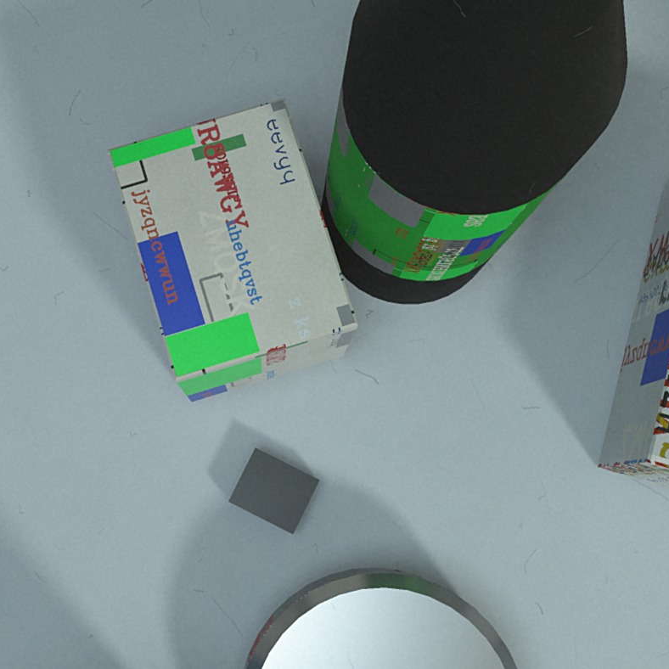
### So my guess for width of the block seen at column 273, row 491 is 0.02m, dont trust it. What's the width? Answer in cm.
2.3 centimeters

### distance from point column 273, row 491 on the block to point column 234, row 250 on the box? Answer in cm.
8.7 centimeters

